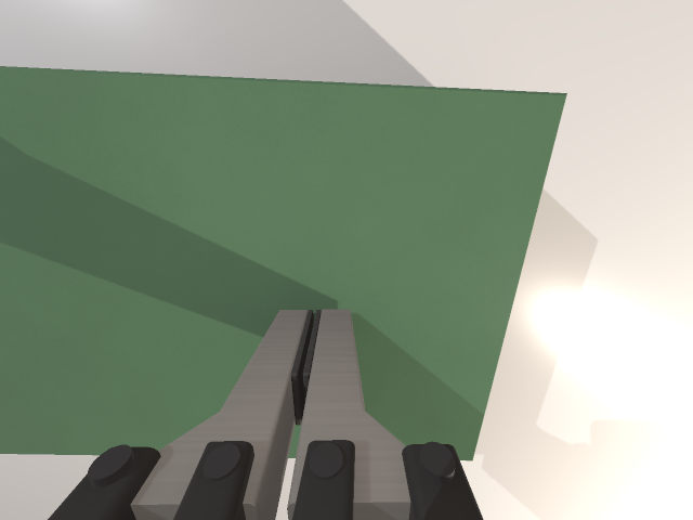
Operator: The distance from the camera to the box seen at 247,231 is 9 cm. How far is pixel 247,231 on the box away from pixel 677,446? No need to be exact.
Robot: 35 cm
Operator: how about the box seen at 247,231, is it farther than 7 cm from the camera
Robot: yes
